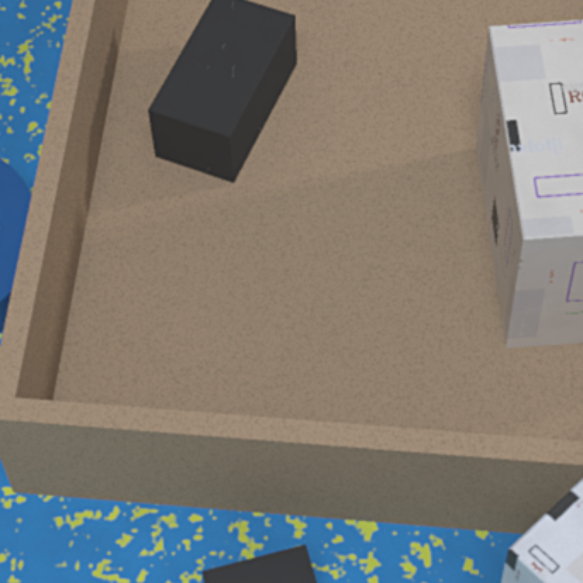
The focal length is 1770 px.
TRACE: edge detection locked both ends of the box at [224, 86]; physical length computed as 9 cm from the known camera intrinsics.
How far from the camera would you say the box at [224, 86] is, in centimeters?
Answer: The camera is 85.9 centimetres from the box at [224, 86].
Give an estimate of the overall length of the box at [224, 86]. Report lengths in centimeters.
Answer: 9 centimetres end to end.
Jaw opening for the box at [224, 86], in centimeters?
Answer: 5.4 centimetres wide.
